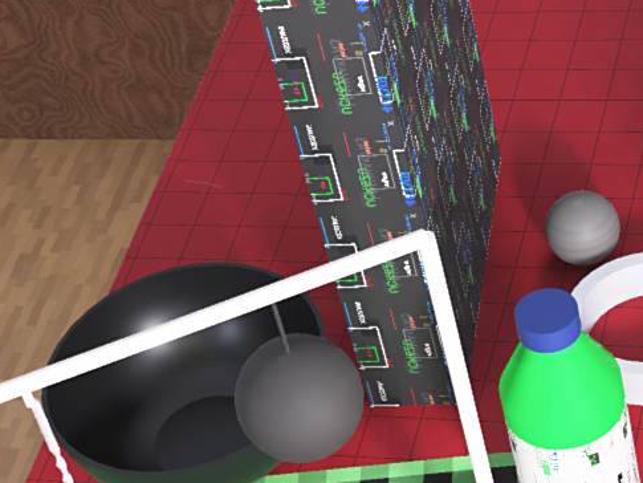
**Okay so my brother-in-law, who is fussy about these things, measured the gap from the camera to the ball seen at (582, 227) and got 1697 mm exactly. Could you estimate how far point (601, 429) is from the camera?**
The z-distance from the camera to point (601, 429) is 1425 mm.

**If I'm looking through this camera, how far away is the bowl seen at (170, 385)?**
The bowl seen at (170, 385) is at a depth of 1716 mm.

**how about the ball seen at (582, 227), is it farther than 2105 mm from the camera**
No

